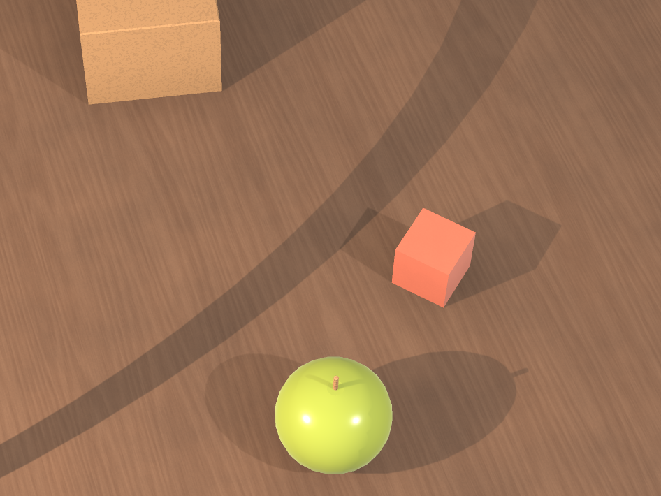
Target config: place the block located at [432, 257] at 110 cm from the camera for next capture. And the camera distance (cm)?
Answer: 96.9 cm.
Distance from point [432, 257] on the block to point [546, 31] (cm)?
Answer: 21.2 cm.
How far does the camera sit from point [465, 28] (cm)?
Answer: 110.6 cm.
